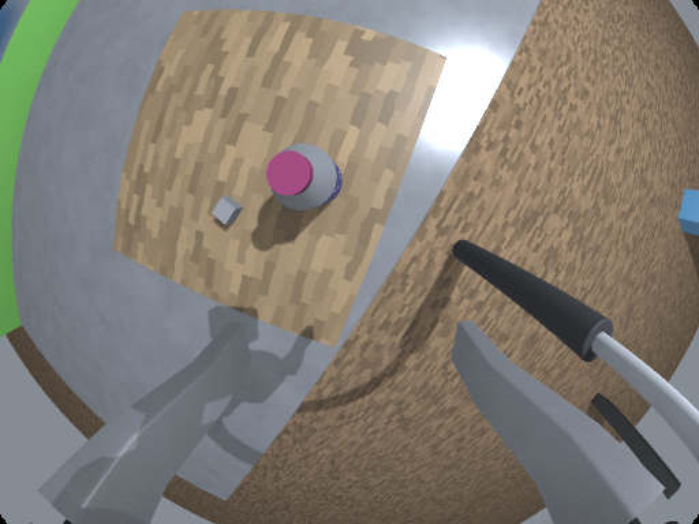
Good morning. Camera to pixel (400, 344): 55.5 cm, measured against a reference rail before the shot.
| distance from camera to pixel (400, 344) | 55.5 cm |
